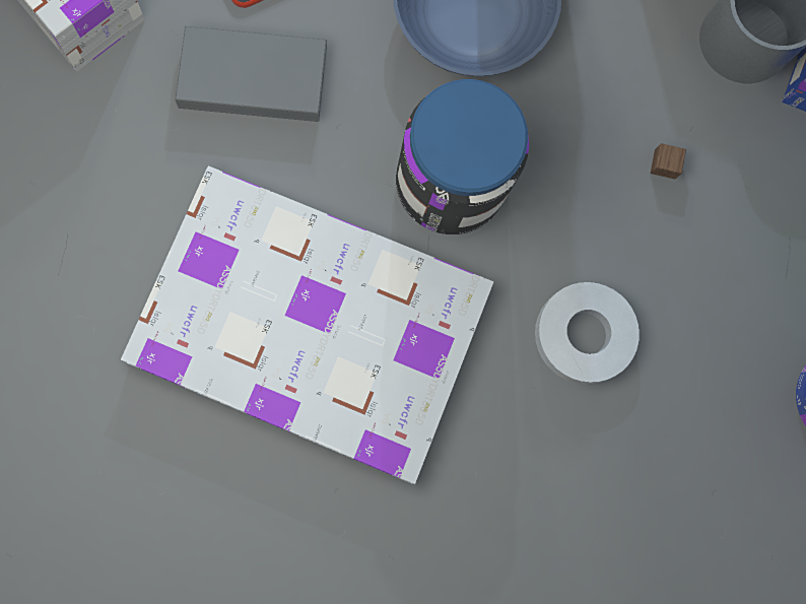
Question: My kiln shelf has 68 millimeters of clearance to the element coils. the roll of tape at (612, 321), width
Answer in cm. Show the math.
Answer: Depth ≈ 89.7 cm
Endpoints: (540, 353), (633, 313)
Size in the image = √((633 - 540)² + (353 - 313)²) = 101 px
Focal length ≈ 1250 px
Actual size = depth · size in the image / focal length = 89.7 · 101 / 1250 = 7.2 cm
